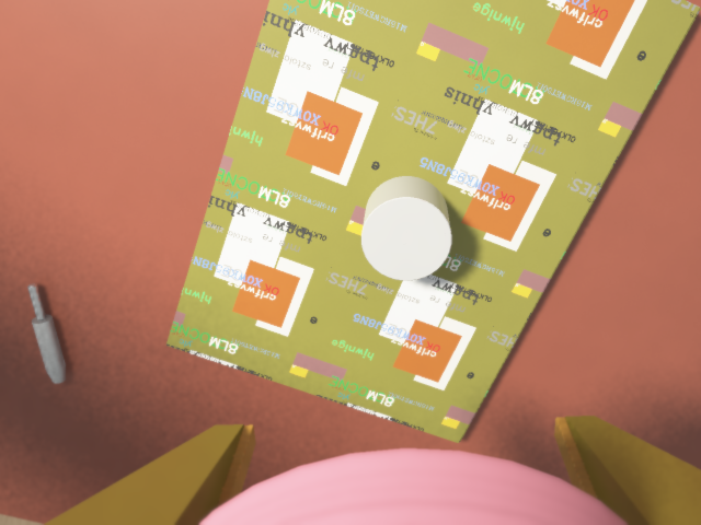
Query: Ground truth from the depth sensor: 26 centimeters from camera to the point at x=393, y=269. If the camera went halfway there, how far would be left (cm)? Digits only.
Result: 13
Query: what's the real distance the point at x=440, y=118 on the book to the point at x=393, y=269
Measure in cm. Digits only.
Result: 6
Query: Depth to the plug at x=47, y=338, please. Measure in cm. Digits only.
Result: 32
